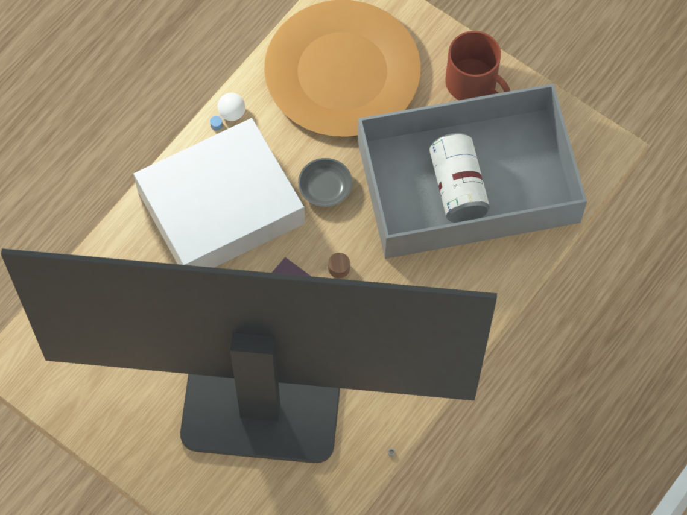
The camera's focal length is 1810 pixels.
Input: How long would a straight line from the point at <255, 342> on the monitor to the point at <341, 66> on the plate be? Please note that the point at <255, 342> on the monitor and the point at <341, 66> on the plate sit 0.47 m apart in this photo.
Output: 0.47 m
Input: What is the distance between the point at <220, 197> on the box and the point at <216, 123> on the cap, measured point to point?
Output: 0.11 m
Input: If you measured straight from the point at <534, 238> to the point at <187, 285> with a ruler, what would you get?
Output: 0.51 m
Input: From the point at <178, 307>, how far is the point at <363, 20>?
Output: 0.55 m
